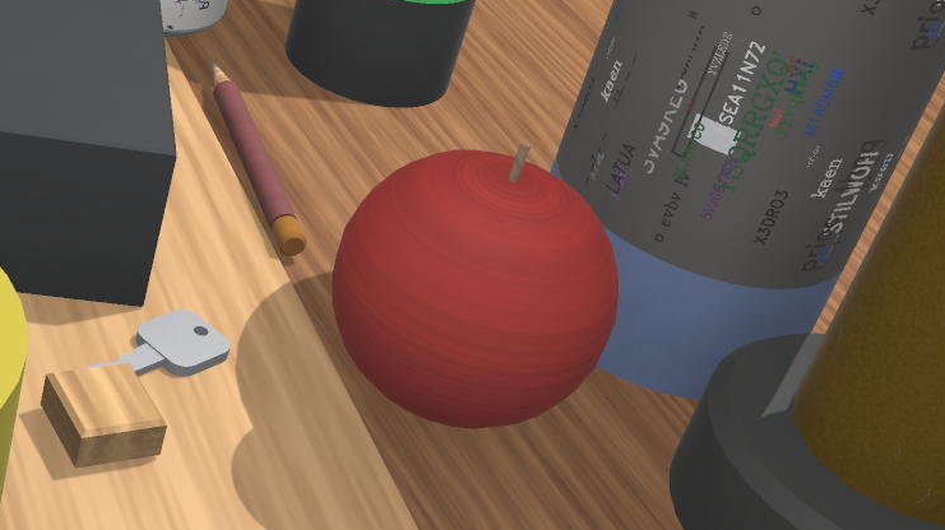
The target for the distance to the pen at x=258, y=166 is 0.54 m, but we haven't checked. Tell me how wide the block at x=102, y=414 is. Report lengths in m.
0.025
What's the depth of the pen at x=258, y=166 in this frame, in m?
0.513
